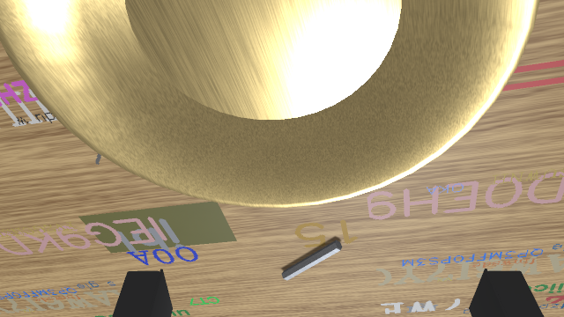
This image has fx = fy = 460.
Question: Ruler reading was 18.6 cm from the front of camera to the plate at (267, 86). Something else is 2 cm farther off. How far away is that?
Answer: 20.6 cm

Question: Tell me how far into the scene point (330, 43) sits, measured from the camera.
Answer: 17.1 cm

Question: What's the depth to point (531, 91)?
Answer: 18.8 cm

